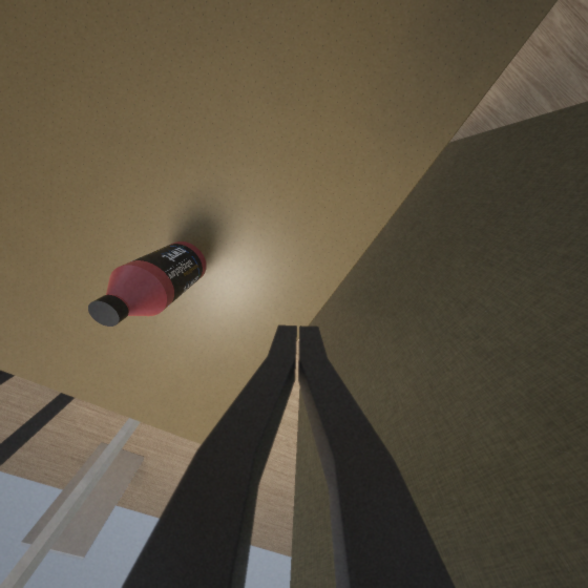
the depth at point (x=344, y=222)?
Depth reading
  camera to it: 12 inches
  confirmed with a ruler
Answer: The stated value is 12 inches.
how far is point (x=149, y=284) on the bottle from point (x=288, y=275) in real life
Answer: 7.3 inches
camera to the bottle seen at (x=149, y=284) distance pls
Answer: That's 9.3 inches.
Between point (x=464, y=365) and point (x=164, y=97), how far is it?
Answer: Straight line: 23.3 inches.
